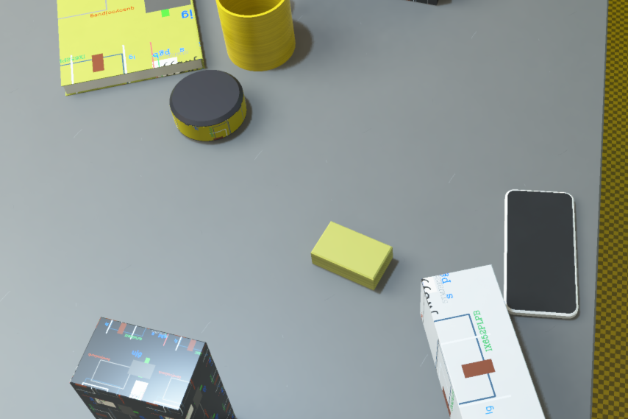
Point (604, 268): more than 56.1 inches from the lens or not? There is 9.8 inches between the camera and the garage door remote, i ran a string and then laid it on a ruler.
yes
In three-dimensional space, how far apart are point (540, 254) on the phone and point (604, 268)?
33.1 inches
